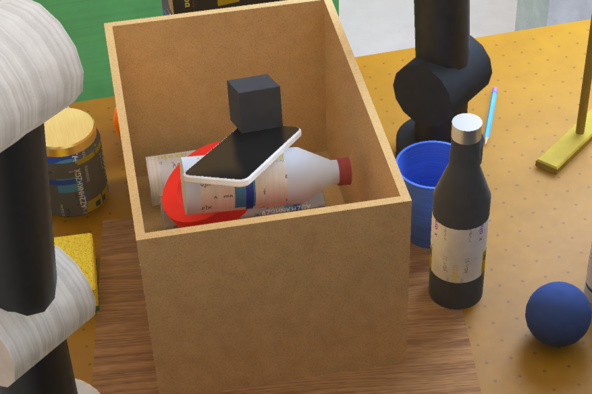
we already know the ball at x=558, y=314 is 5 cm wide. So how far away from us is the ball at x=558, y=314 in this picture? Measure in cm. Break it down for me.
Physical size = 5.0 cm (your figure)
Edge pixels: (535, 291), (581, 337)
Size in pixels = √((581 - 535)² + (337 - 291)²) = 65 px
Focal length ≈ 1330 px
Distance = focal length · physical size / size in pixels = 1330 · 5.0 / 65 = 102.3 cm
